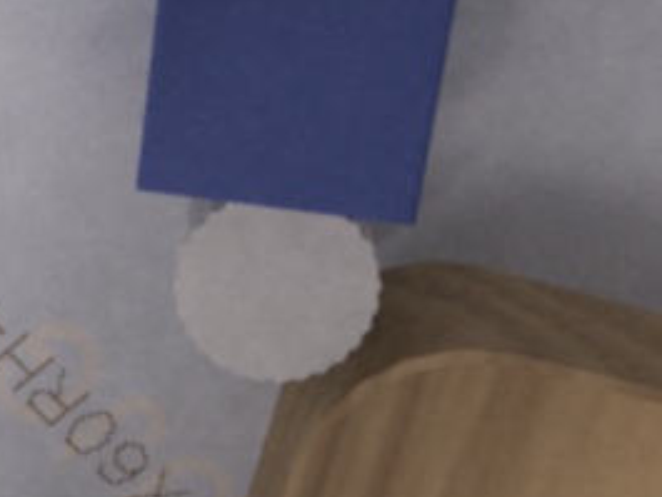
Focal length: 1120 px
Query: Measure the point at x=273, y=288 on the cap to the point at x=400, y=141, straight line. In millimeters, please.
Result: about 31 mm
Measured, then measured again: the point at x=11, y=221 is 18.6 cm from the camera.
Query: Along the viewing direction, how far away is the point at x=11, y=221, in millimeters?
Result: 186 mm
